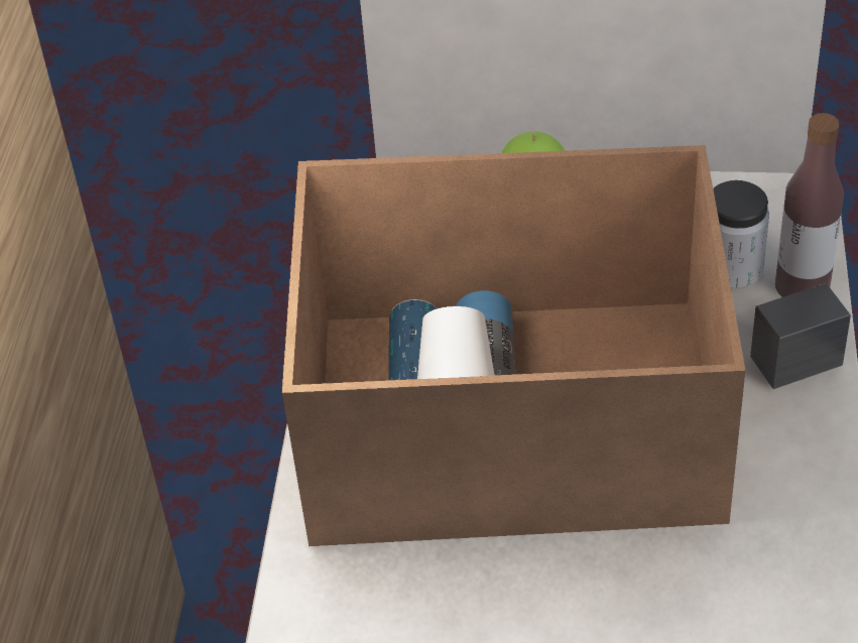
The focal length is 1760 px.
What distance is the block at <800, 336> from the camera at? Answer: about 1.77 m
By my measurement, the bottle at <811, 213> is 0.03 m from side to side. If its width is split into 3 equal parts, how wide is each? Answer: 0.01 m
